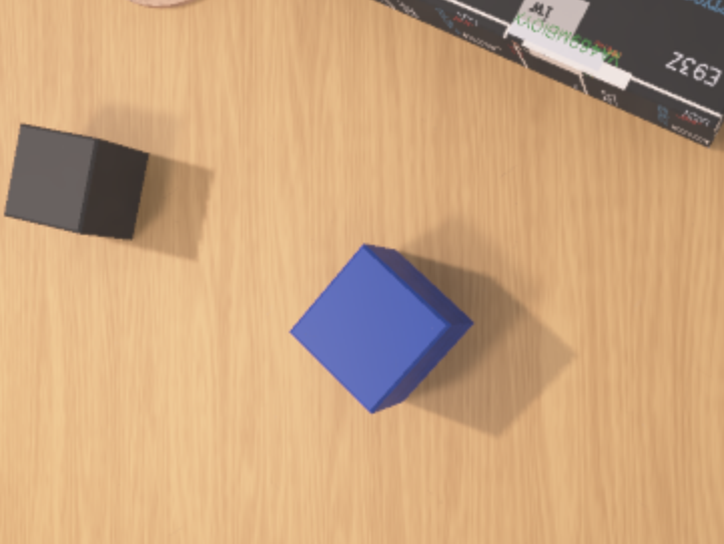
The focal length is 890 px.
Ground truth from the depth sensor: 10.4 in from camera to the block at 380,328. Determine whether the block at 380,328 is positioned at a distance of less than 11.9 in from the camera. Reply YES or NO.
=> YES
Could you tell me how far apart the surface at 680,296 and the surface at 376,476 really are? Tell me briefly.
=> 4.6 in
